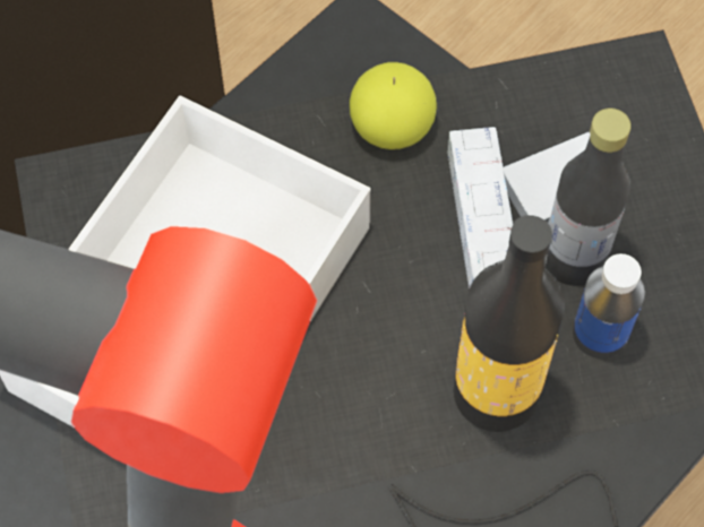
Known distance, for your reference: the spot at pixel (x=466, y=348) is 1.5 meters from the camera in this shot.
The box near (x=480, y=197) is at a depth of 1.7 meters.
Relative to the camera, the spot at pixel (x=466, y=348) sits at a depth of 1.5 meters.
